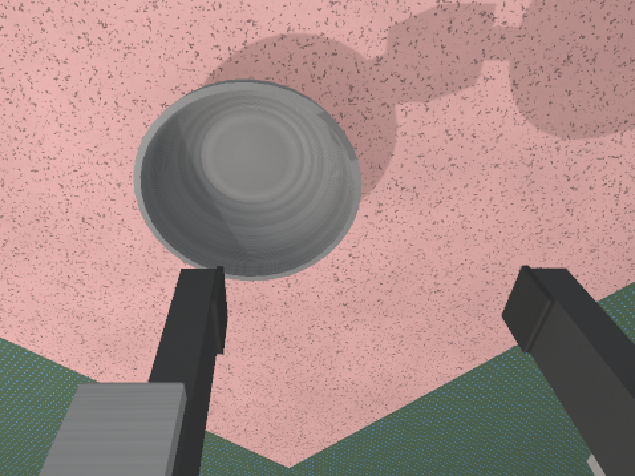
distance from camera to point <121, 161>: 21 cm
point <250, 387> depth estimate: 33 cm
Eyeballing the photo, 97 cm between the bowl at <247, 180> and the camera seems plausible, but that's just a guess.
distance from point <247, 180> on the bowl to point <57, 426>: 236 cm
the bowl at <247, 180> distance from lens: 22 cm
